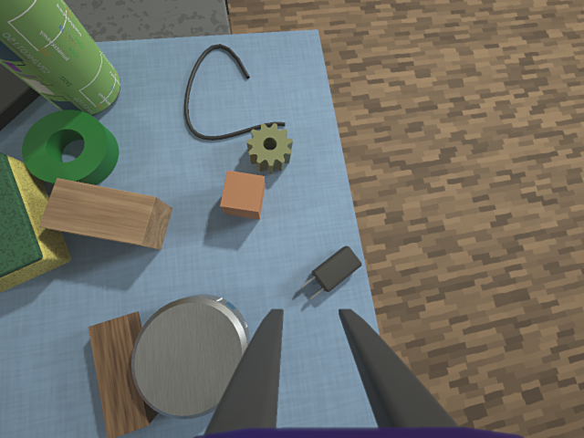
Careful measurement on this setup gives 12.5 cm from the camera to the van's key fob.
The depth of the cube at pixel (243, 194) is 22.8 cm.
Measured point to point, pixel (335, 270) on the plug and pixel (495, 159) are 107.9 cm apart.
